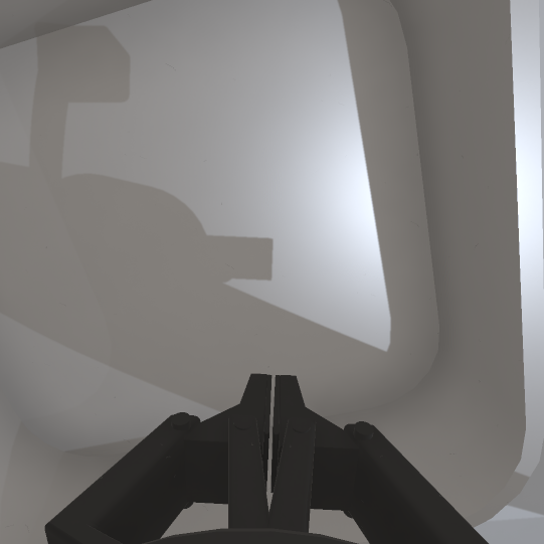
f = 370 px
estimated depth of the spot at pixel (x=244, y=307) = 23 cm
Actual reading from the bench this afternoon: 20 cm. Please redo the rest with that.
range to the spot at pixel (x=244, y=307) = 20 cm
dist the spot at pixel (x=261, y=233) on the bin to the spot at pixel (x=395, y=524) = 14 cm
